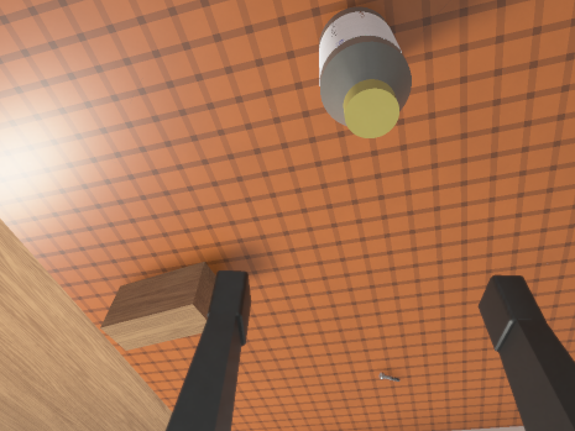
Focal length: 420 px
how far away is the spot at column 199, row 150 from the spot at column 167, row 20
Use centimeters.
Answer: About 11.5 cm, straight-line.
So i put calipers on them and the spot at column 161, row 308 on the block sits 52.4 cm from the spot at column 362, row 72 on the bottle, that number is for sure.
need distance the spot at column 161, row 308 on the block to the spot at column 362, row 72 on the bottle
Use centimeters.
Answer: 52.4 cm, going by the figure you gave.
